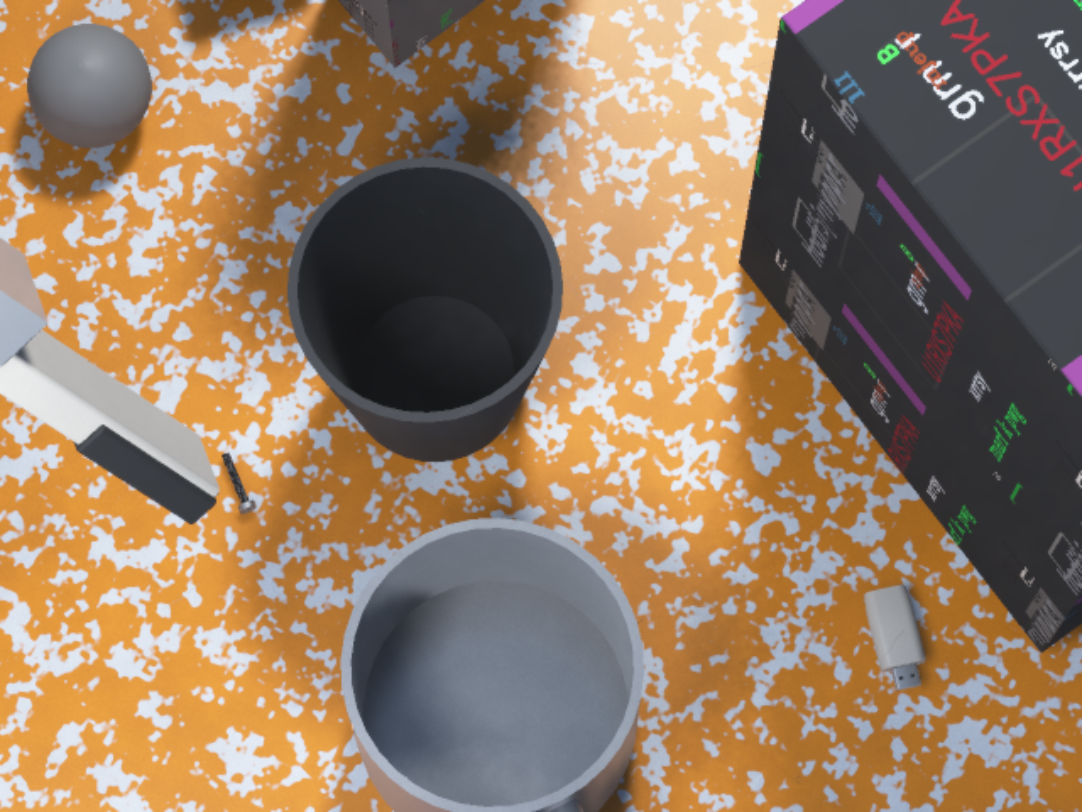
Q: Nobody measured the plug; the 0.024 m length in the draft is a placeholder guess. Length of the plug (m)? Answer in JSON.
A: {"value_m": 0.032}
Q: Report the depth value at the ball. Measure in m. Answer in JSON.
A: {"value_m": 1.179}
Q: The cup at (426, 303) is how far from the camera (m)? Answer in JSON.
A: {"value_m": 1.197}
